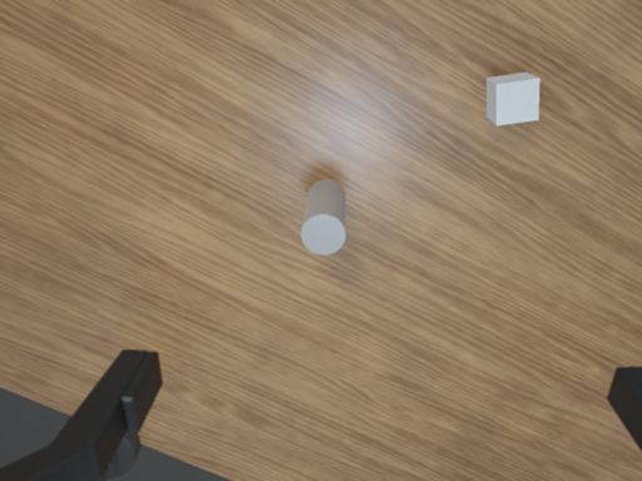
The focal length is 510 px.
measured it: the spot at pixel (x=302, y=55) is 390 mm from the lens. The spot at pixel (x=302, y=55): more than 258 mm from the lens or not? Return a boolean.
true
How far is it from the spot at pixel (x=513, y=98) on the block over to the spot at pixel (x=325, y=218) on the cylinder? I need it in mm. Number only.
161
